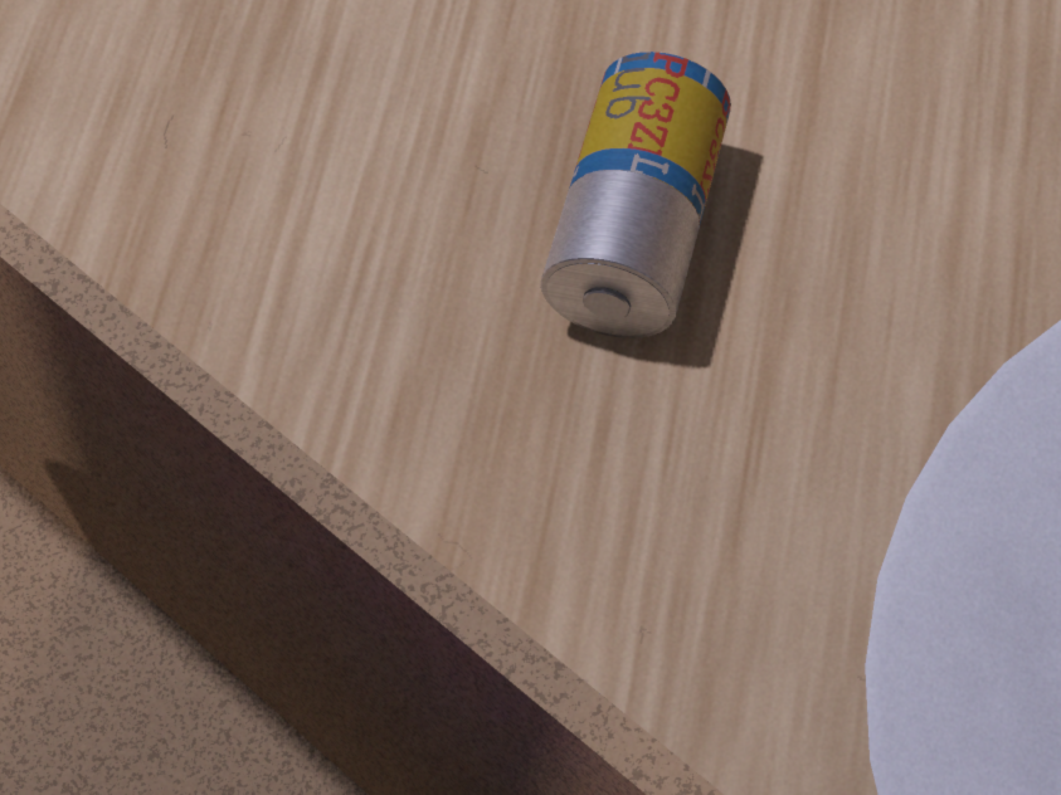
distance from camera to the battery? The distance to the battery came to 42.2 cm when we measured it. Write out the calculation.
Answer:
Distance from the camera ≈ 42.2 cm (your figure)
There's nothing to calculate: the depth is 42.2 cm.
